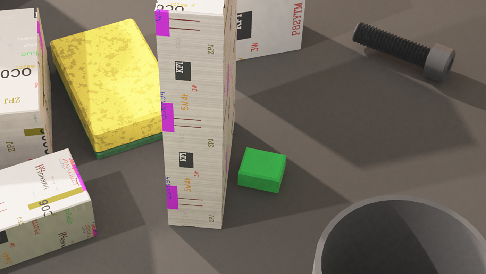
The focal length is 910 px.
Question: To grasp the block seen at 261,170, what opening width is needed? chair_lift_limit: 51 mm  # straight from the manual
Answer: 27 mm

